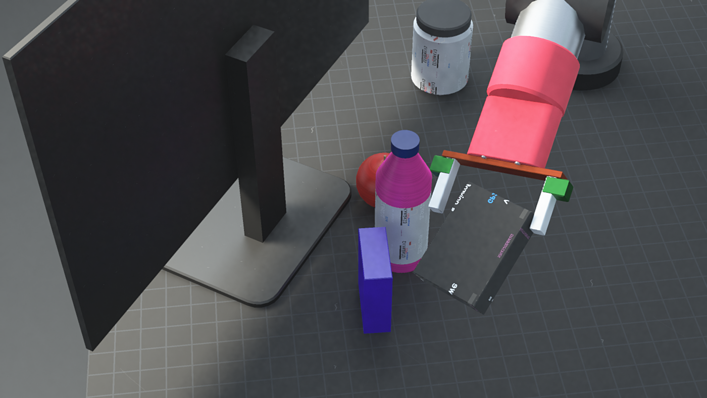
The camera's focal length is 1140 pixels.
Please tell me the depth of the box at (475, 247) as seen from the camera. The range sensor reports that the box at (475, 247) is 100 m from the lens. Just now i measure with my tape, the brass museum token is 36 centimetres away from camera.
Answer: It looks closer to 100.7 centimetres, so I'd double-check that 100 m.
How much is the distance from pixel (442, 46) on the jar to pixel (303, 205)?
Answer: 28 centimetres.
